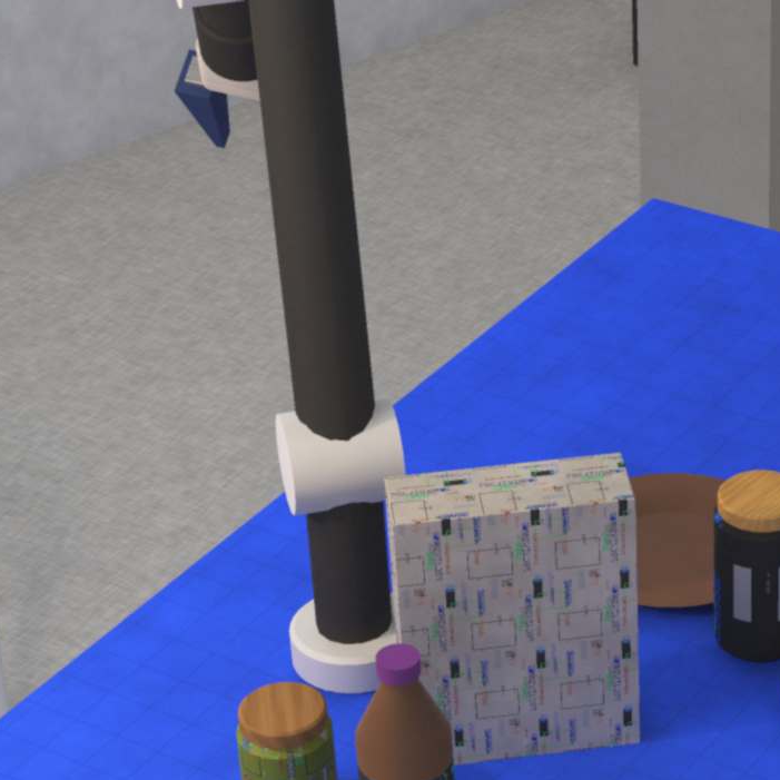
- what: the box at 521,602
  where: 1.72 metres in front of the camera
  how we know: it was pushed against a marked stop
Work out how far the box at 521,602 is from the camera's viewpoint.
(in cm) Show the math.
Distance ≈ 172.0 cm, as given
Answer: 172.0 cm
